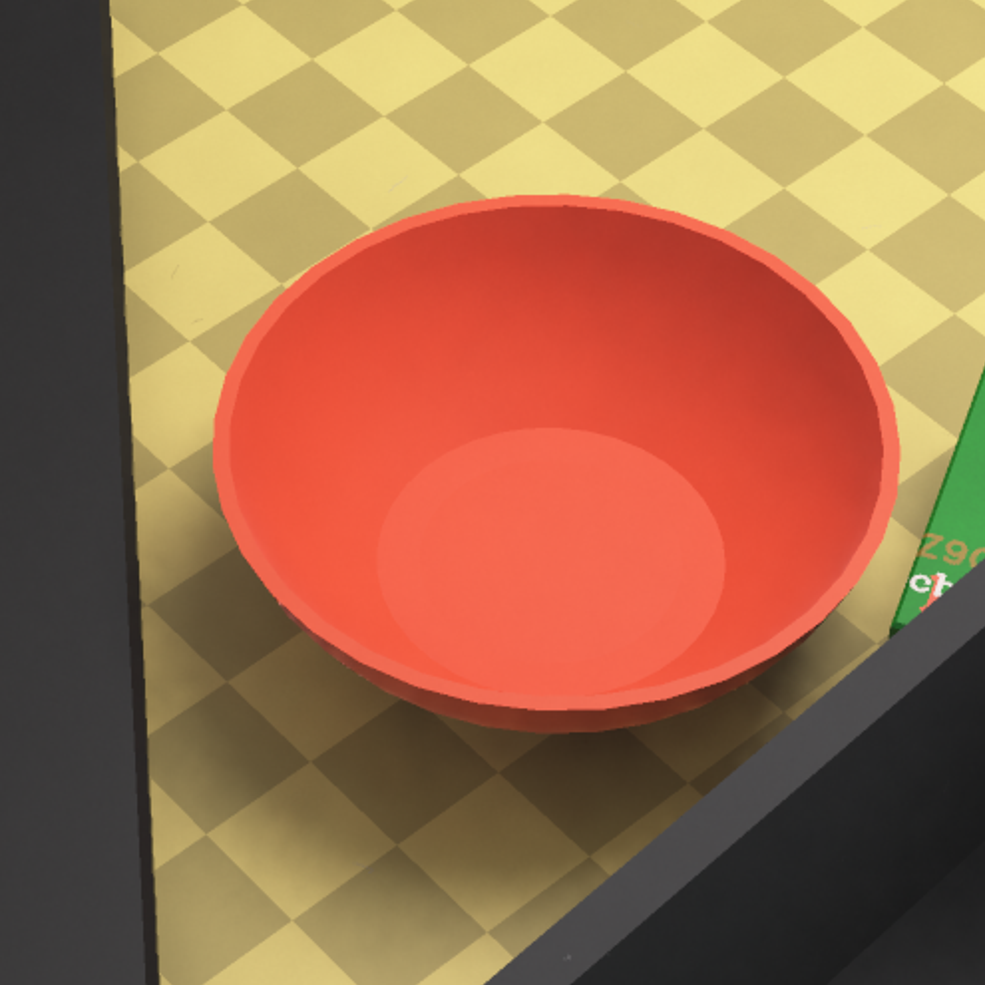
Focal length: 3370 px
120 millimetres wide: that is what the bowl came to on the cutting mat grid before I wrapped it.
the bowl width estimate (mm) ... 120
